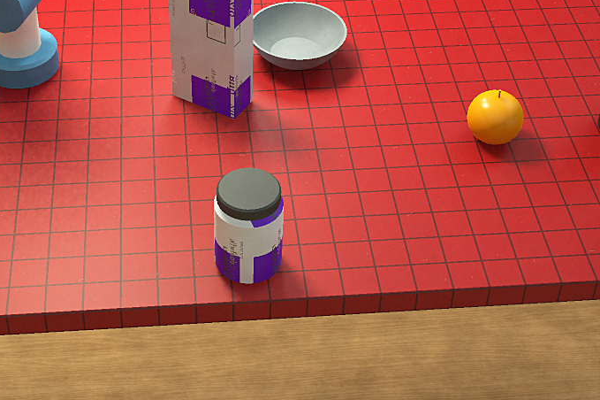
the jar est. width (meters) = 0.066
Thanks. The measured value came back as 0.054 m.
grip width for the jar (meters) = 0.054
